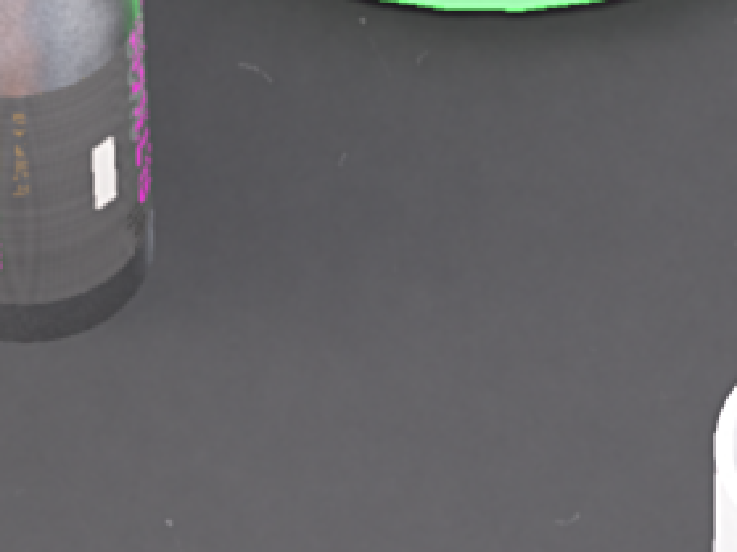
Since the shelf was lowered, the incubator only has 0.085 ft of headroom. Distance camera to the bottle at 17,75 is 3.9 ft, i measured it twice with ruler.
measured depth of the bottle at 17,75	3.9 ft
